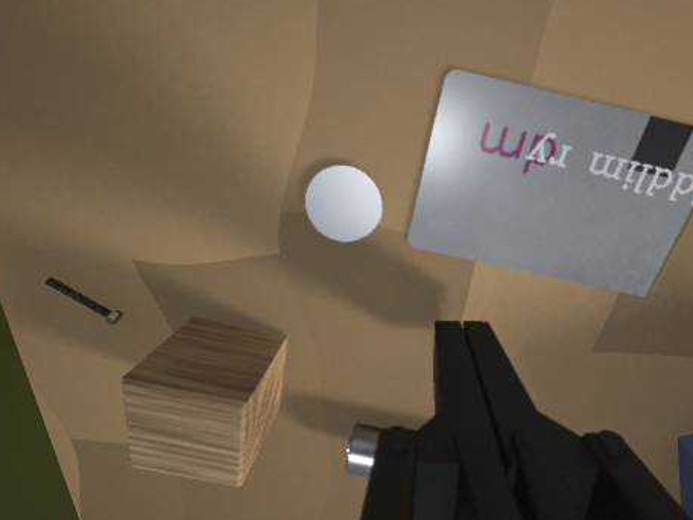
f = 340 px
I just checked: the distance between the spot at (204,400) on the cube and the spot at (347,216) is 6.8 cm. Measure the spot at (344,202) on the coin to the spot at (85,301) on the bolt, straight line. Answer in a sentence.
It comes to 10.4 cm.
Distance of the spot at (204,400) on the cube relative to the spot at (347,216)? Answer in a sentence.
No need to estimate: it's 6.8 cm.
